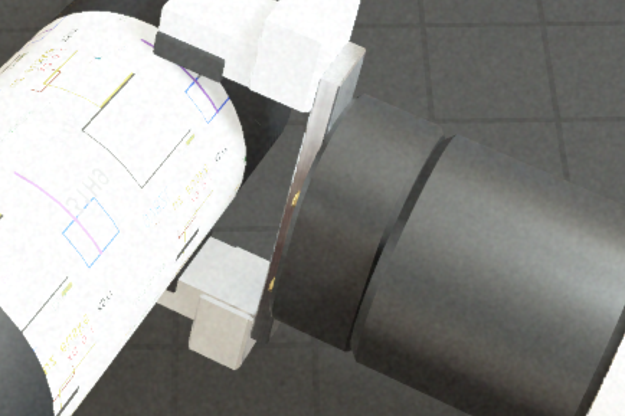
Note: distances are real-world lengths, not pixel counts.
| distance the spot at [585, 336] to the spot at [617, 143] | 26 cm. |
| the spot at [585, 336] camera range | 40 cm. |
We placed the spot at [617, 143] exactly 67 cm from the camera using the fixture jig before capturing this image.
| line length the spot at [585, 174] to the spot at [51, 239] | 33 cm. |
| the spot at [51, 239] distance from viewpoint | 38 cm. |
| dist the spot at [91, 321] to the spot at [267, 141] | 11 cm. |
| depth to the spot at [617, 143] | 67 cm. |
